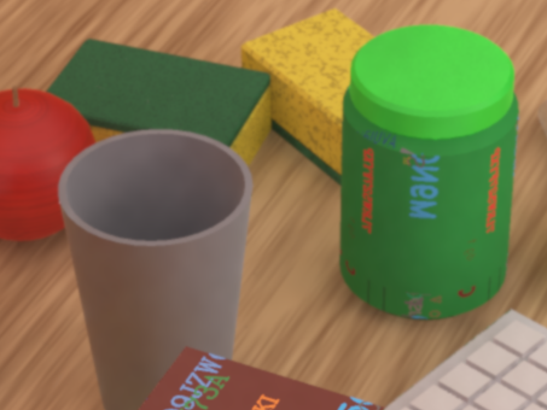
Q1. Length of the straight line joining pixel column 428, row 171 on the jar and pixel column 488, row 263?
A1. 6.7 cm.

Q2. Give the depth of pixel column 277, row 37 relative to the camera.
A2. 111.2 cm.

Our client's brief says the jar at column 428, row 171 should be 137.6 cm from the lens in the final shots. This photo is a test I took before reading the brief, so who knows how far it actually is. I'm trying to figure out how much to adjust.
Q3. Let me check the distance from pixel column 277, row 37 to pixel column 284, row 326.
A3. 18.4 cm.

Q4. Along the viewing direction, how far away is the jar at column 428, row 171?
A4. 93.8 cm.

